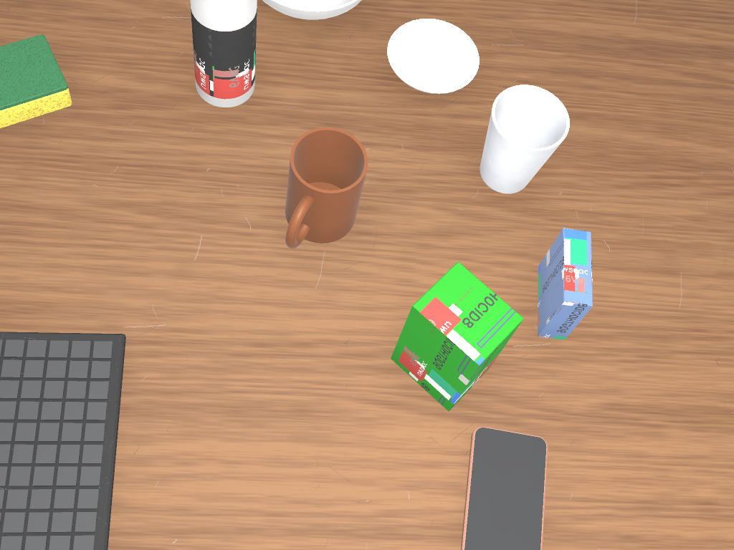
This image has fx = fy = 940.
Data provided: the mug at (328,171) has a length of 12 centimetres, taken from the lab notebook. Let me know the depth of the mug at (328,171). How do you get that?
True size ≈ 12.0 cm, as given
Edge pixels: (321, 243), (332, 127)
Size in the image = sqrt((332 - 321)^2 + (243 - 127)^2) = 117 px
Distance from the camera = focal length * true size / size in the image = 940 * 12.0 / 117 = 96.4 cm
